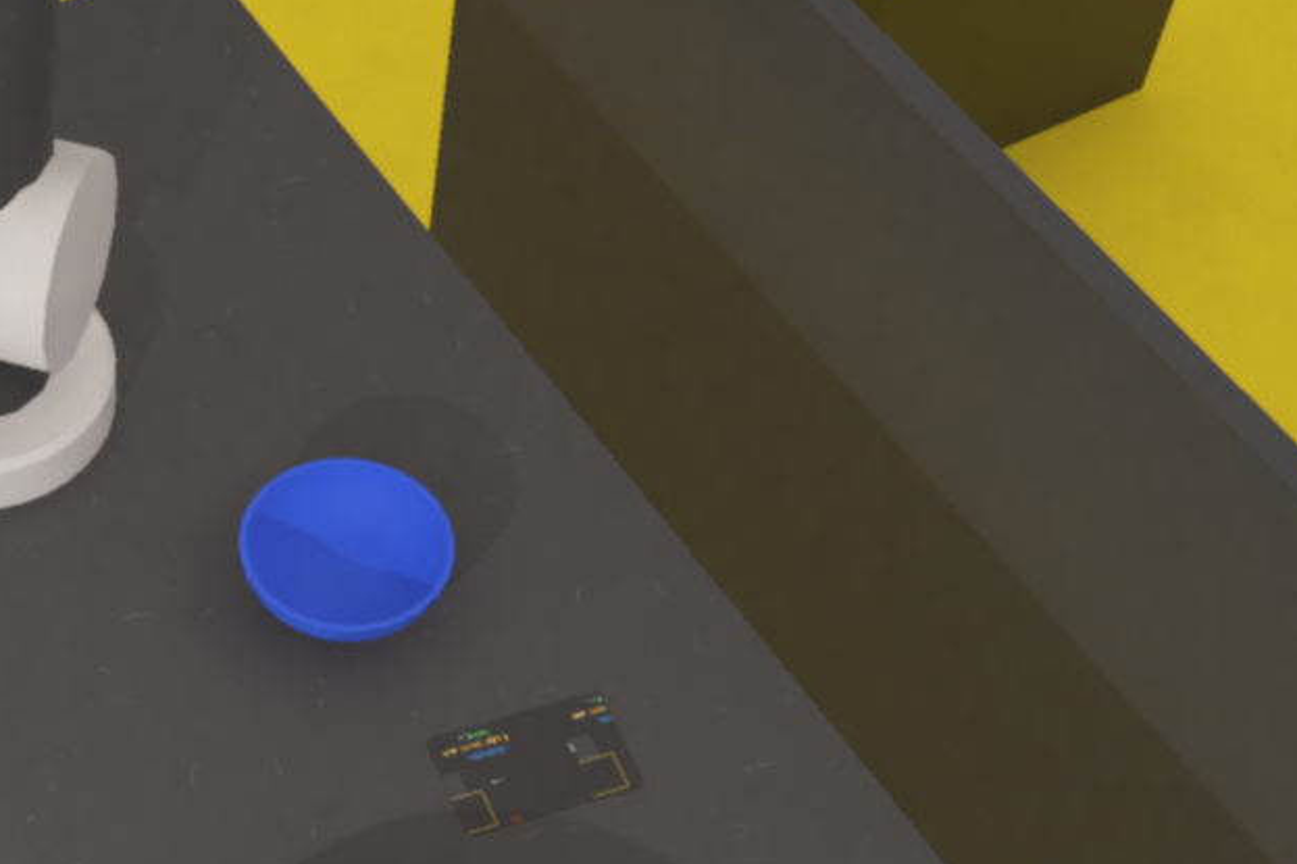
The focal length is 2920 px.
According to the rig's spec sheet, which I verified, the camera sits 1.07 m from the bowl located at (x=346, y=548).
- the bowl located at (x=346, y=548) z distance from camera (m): 1.07
